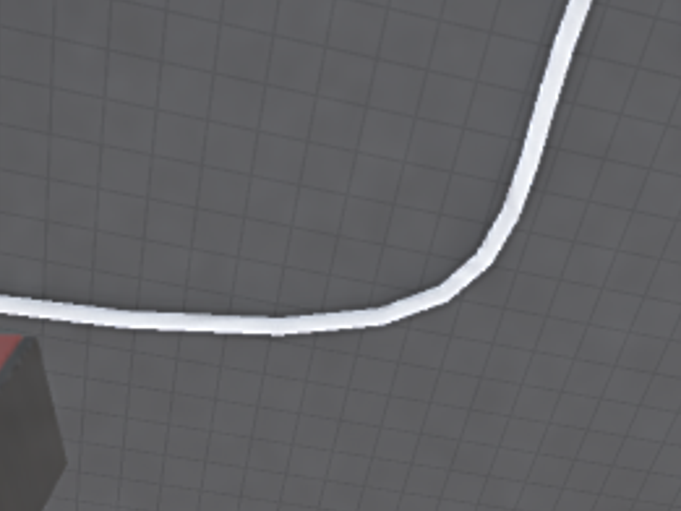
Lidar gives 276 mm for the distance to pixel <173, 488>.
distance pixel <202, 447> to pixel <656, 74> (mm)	161
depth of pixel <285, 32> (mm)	205
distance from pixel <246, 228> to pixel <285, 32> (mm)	51
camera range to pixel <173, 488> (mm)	276
